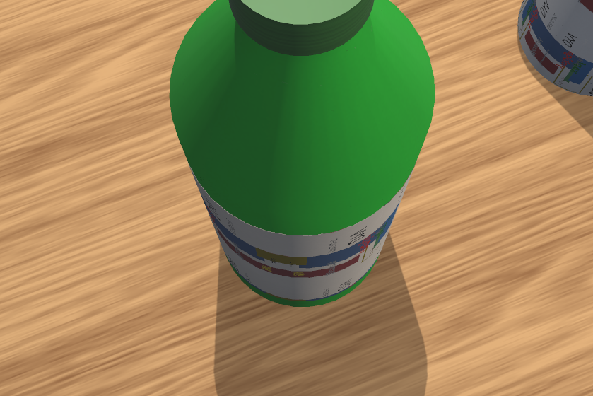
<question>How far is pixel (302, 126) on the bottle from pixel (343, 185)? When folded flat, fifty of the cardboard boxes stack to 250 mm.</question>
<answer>about 22 mm</answer>
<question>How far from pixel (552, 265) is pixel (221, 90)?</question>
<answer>about 207 mm</answer>
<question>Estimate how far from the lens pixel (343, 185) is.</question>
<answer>about 203 mm</answer>
